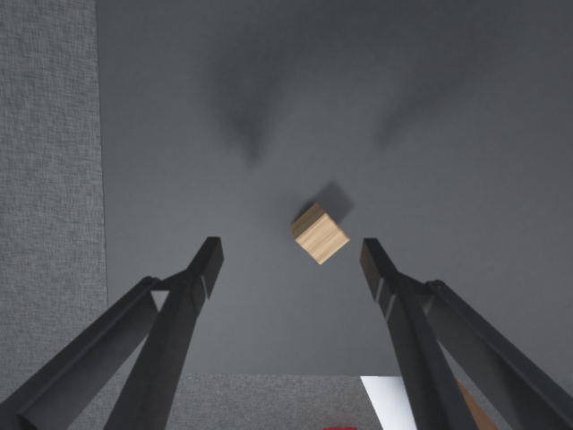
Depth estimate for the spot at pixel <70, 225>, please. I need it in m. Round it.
0.8
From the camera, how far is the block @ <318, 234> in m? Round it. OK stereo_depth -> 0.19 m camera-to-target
0.19
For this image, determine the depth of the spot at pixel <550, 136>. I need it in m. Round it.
0.22
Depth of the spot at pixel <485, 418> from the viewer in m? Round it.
0.98
